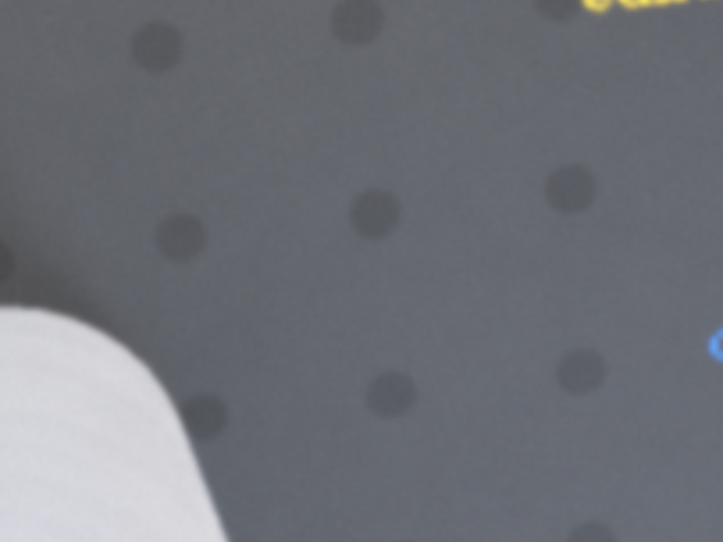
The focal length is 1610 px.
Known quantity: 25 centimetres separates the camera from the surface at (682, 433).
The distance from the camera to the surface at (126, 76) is 22 centimetres.
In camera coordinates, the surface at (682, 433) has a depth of 25 centimetres.
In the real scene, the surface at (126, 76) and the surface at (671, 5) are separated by 8 centimetres, point to point.
